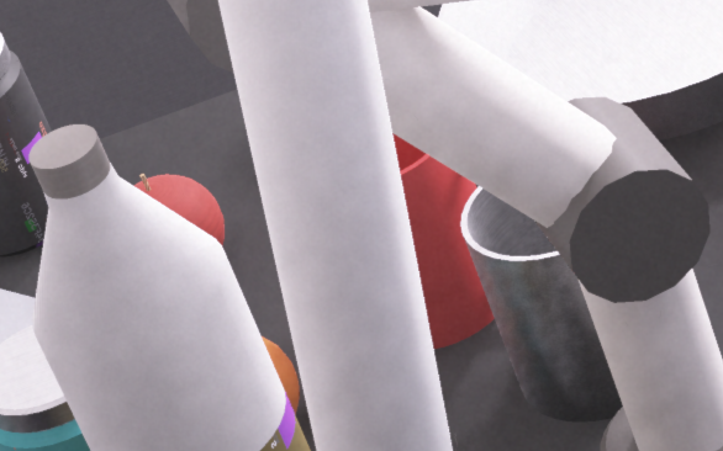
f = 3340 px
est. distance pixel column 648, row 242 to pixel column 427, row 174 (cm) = 24
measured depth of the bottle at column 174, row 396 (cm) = 140
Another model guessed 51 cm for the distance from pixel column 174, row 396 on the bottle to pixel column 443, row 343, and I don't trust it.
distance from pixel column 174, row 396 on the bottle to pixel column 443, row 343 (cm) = 34
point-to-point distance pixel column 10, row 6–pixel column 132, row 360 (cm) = 270
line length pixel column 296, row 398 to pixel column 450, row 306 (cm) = 9
